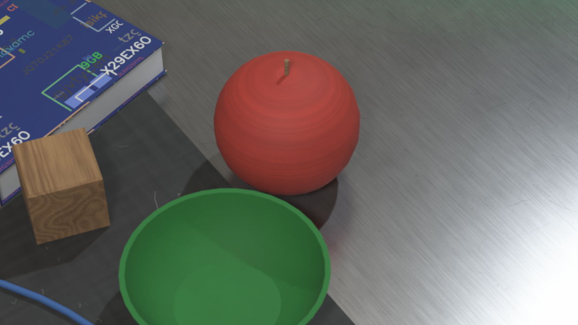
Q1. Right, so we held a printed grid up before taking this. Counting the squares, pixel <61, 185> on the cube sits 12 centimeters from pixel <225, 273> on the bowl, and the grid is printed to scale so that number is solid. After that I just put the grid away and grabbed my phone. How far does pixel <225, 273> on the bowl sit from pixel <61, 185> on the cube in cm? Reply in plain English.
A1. I get 12cm.

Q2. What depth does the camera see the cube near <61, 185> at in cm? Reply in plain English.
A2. It's 85.1cm away.

